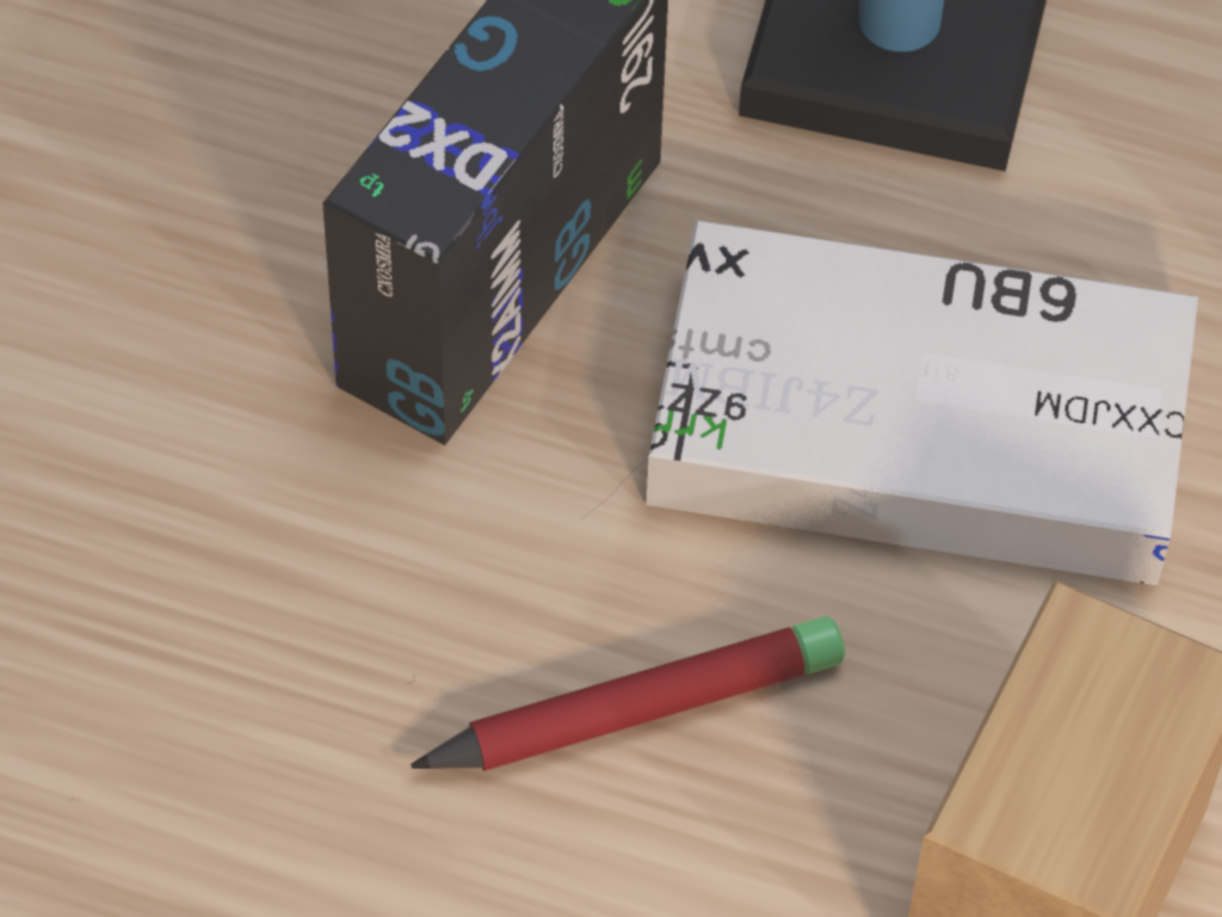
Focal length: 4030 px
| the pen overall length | 9.1 cm |
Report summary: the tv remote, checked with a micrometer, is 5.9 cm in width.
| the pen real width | 1 cm |
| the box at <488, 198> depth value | 80.1 cm |
